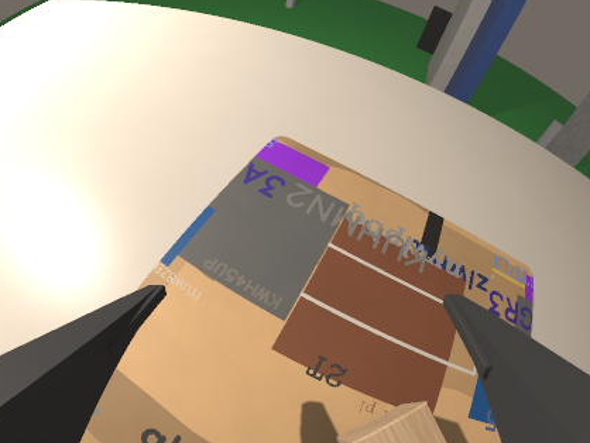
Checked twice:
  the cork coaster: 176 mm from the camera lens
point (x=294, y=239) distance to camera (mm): 196
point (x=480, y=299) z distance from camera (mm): 188
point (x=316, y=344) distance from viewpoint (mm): 160
